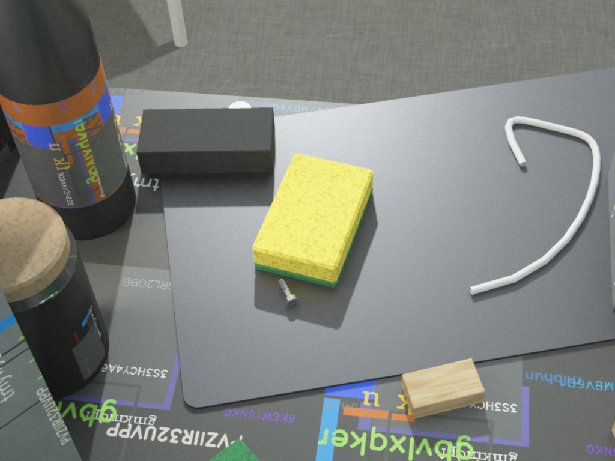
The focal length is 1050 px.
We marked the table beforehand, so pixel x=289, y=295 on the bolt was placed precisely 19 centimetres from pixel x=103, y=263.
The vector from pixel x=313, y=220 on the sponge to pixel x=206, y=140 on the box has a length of 15 centimetres.
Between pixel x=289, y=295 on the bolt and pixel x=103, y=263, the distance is 19 centimetres.
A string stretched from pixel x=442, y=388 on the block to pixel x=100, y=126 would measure 38 centimetres.
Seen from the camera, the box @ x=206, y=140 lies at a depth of 107 centimetres.
